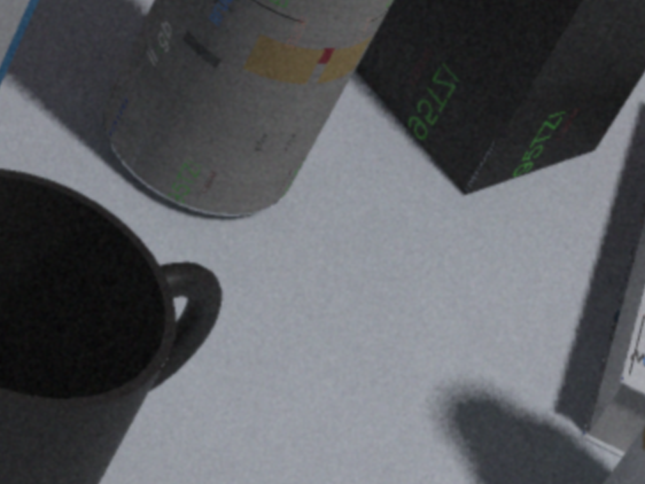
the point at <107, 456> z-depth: 79.5 centimetres
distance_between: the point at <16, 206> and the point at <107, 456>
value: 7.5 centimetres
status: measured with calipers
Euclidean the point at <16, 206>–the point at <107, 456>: 7.5 centimetres
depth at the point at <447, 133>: 101.6 centimetres
